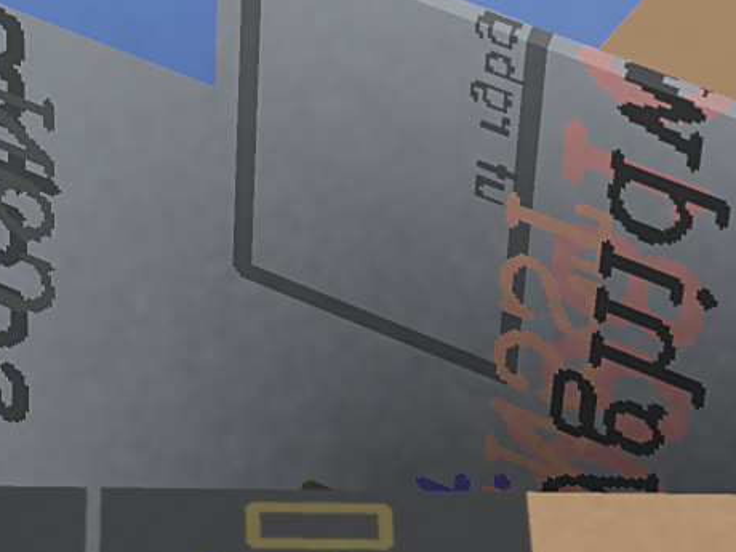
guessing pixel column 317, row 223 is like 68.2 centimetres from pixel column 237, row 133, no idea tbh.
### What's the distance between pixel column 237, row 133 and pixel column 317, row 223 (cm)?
0.9 centimetres

